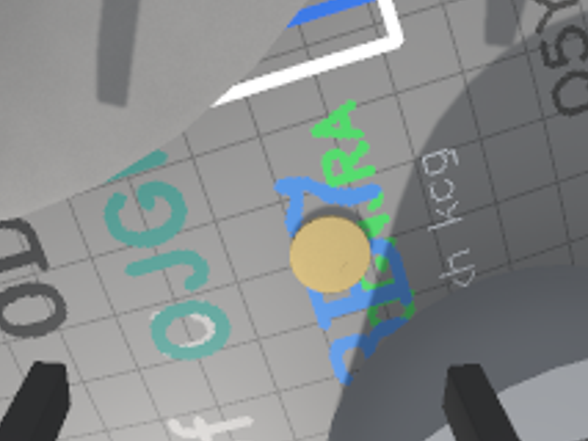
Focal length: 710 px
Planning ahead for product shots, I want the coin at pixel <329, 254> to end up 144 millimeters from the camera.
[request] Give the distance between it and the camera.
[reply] 170 millimeters
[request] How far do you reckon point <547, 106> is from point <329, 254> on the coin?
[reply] 64 millimeters
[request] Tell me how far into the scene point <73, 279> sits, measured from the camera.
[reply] 175 millimeters
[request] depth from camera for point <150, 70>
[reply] 146 millimeters
